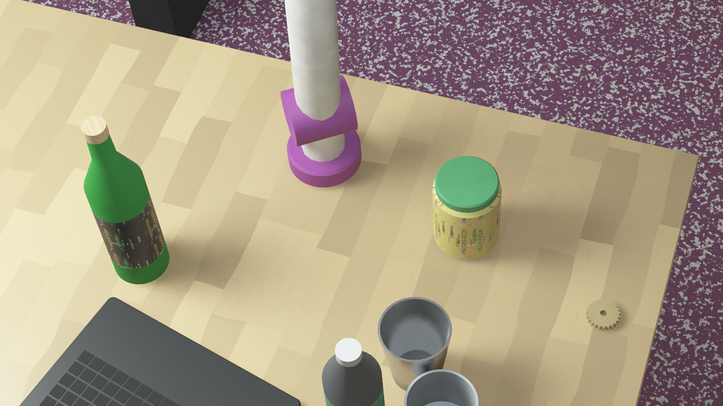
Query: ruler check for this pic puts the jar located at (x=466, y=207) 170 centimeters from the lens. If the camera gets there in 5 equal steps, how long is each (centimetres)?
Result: 34cm.
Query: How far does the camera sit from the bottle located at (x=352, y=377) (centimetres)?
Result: 151cm.
